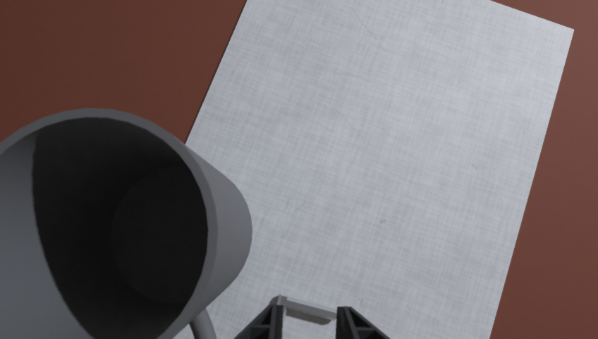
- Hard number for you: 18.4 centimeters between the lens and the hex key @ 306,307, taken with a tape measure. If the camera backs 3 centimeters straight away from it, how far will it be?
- 21.4 centimeters
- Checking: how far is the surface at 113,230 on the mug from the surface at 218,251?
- 11 centimeters
